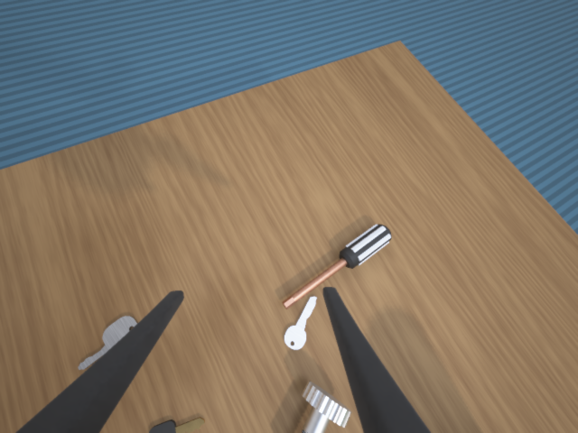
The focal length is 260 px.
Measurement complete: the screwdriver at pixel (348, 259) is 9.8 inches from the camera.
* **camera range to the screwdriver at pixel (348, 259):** 9.8 inches
